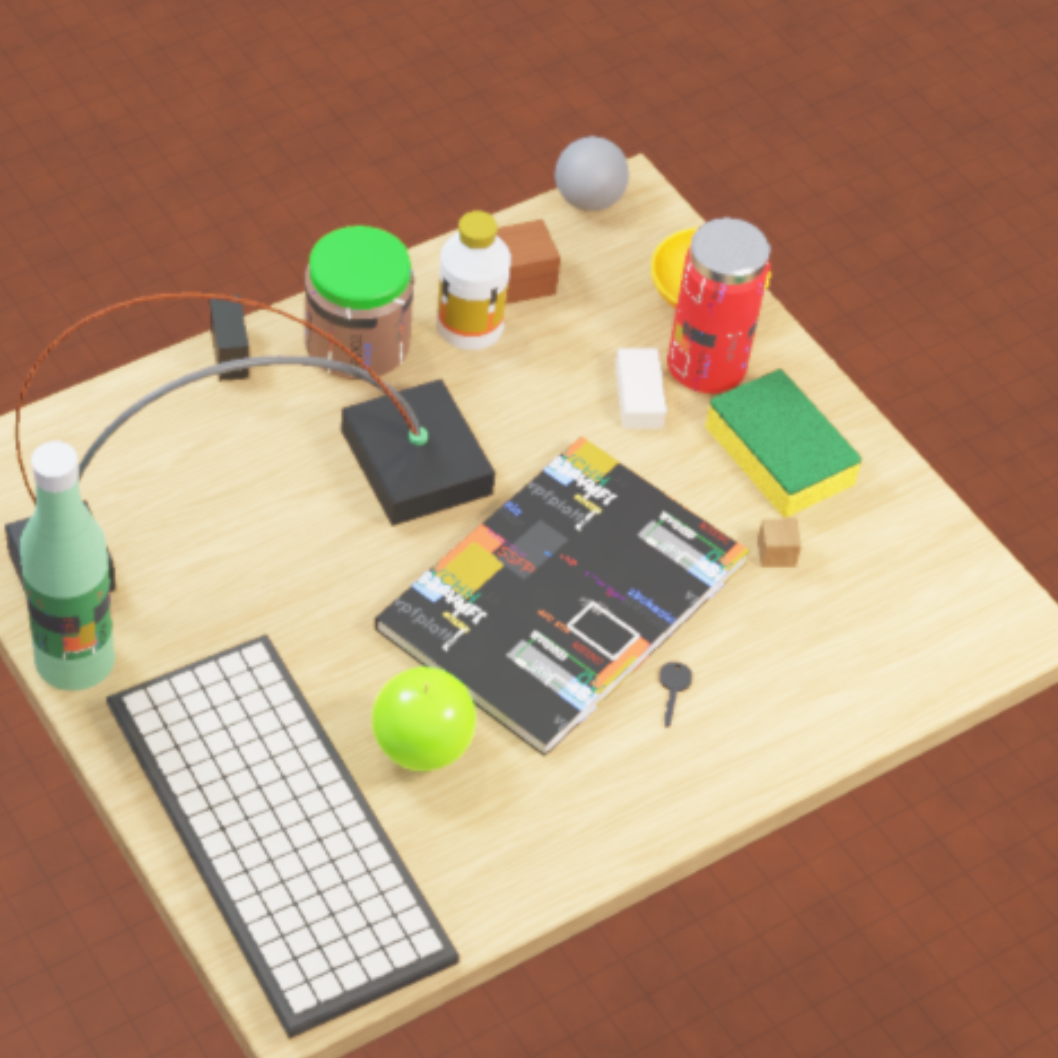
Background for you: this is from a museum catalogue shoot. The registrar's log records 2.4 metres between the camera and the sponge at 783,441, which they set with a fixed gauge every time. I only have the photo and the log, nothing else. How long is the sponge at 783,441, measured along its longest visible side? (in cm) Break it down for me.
Distance from the camera ≈ 240.0 cm, as given
Edges: (736, 387), (831, 497)
Size in the image = √((831 − 736)² + (497 − 387)²) = 145 px
Focal length ≈ 2610 px
True size = distance from the camera × size in the image / focal length = 240.0 × 145 / 2610 = 13.3 cm
